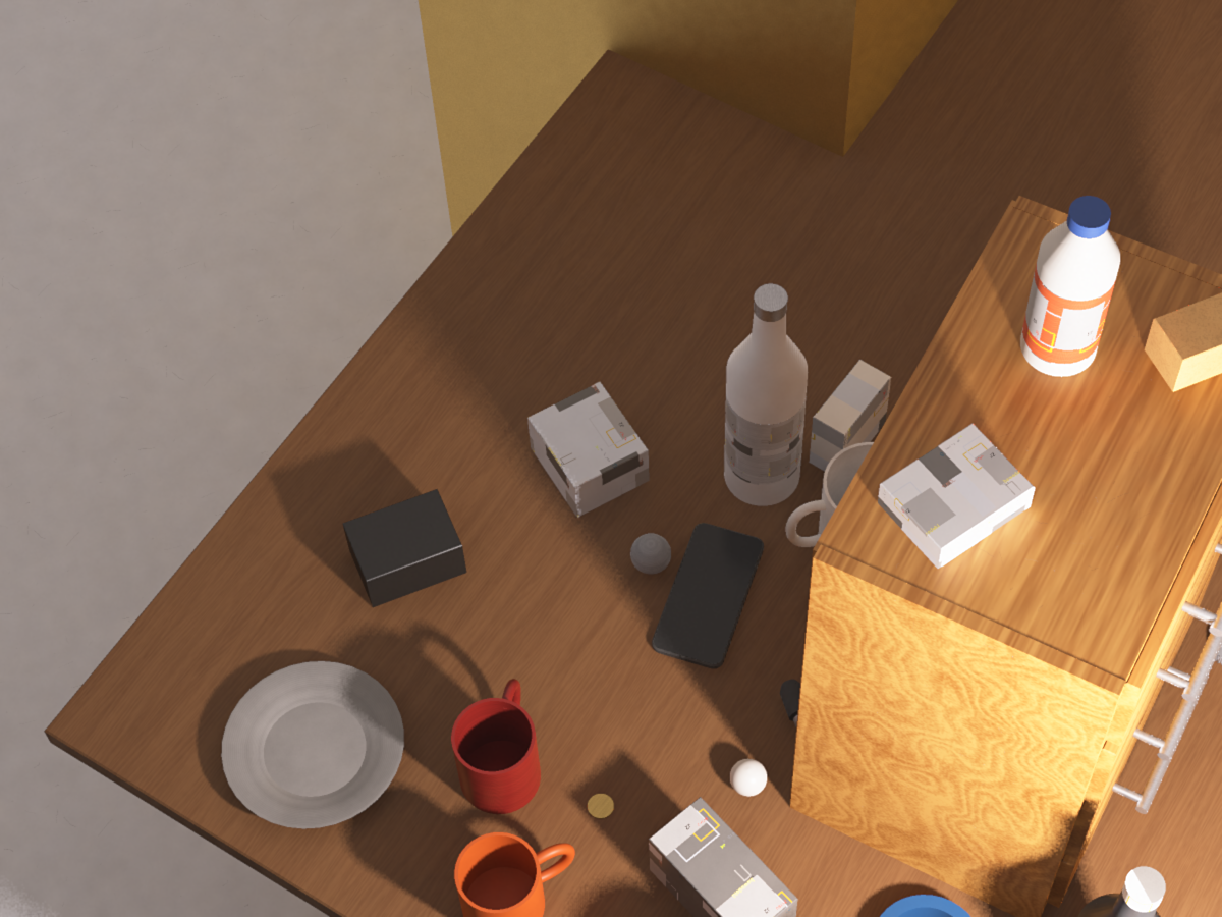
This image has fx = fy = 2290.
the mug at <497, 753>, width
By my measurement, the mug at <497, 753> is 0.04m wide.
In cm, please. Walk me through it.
Physical size = 4.0 cm (your figure)
There's nothing to calculate: the width is 4.0 cm.
